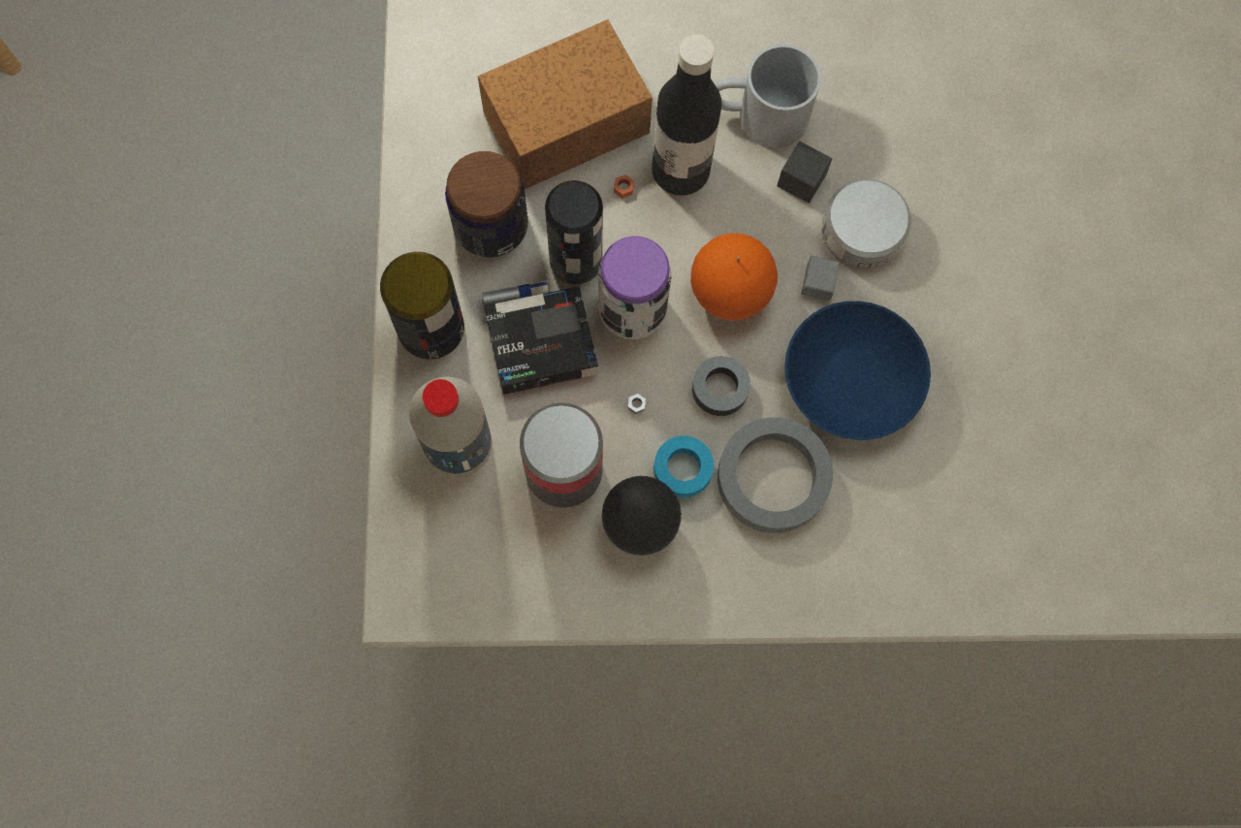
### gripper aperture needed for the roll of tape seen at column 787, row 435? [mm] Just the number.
106

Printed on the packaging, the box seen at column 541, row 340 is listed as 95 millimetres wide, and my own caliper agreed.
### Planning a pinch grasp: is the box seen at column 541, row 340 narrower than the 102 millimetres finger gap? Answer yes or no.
yes

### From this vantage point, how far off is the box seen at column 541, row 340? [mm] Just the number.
1336

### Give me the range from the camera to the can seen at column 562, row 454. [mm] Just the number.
1219

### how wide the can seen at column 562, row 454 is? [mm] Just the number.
72

